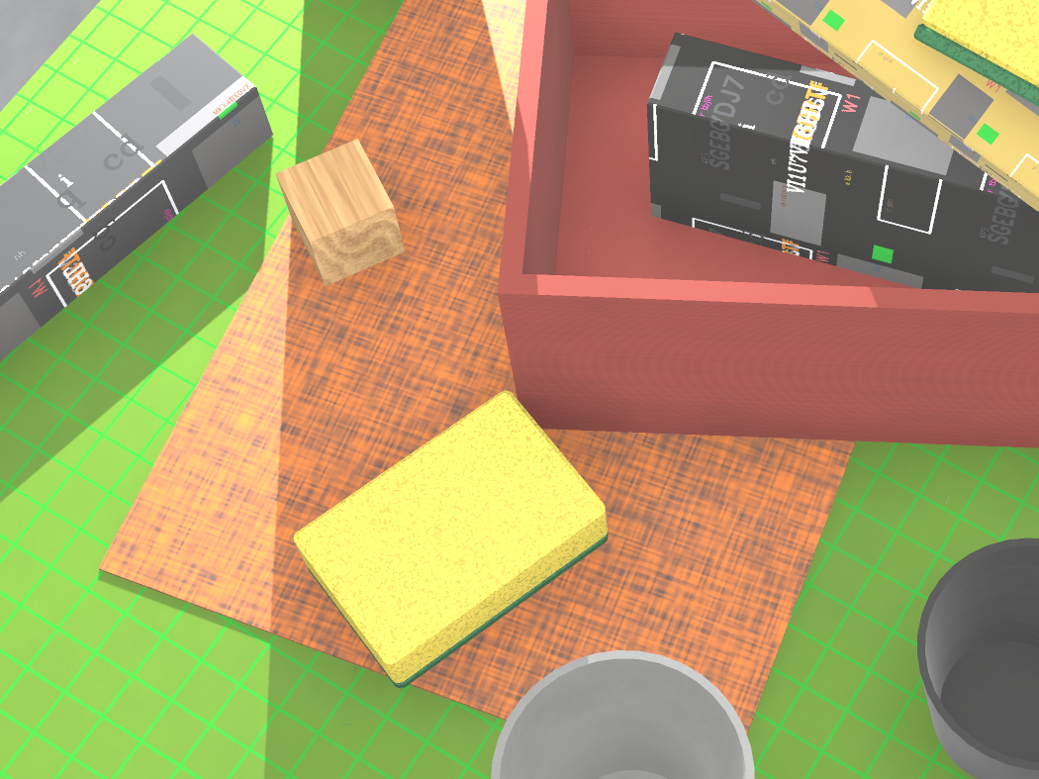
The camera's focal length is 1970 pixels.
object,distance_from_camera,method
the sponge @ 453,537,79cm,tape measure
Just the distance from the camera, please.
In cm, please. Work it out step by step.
Depth ≈ 79.0 cm (given)
There's nothing to calculate: the depth is 79.0 cm.
